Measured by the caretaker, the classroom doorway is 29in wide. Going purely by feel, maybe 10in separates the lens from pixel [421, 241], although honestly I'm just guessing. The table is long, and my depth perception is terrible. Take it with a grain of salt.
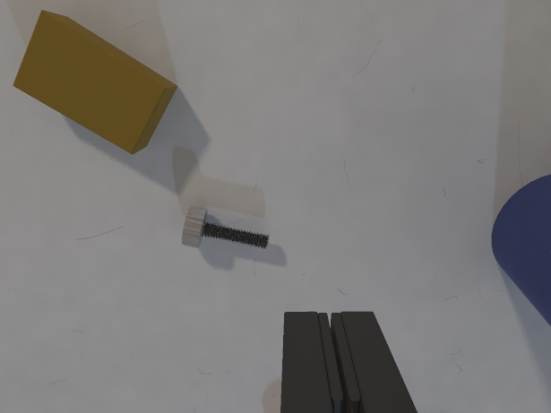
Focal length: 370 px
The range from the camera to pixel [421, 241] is 8in.
